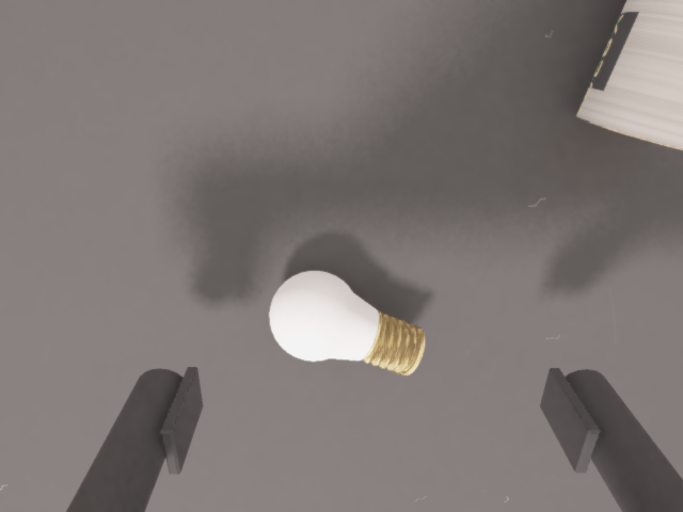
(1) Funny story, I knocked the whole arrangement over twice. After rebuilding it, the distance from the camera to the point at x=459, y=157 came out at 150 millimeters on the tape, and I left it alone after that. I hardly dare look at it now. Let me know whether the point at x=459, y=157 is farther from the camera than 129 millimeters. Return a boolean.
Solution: true
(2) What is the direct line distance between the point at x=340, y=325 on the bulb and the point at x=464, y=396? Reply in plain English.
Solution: Straight line: 78 millimeters.
